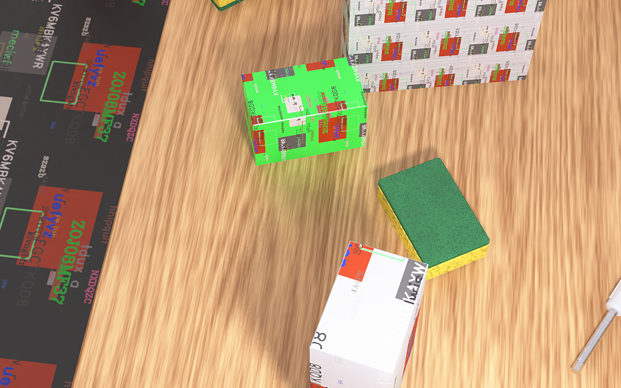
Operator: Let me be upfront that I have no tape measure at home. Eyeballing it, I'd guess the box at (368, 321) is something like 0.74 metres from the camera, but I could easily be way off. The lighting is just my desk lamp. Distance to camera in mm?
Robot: about 838 mm
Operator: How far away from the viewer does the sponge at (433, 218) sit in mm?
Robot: about 1052 mm
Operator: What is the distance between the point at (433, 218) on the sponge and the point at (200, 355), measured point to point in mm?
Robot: about 259 mm
